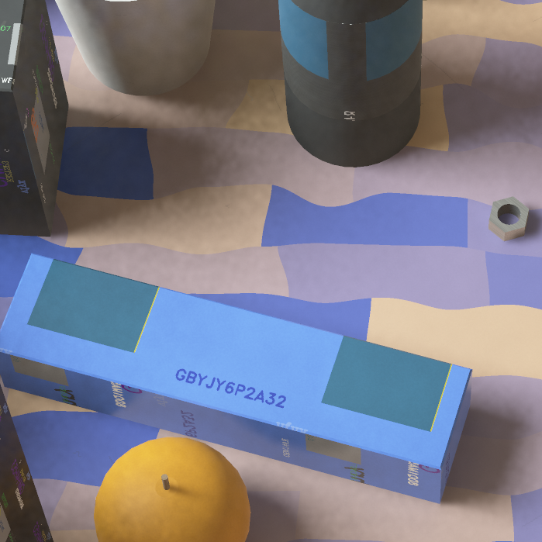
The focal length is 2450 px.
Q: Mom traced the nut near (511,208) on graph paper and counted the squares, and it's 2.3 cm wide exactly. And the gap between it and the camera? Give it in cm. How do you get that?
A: Actual size: about 2.3 cm, as given
Edges: (490, 214), (526, 222)
Size in pixels = sqrt((526 - 490)^2 + (222 - 214)^2) = 37 px
Distance = focal length * actual size / size in pixels = 2450 * 2.3 / 37 = 152.3 cm
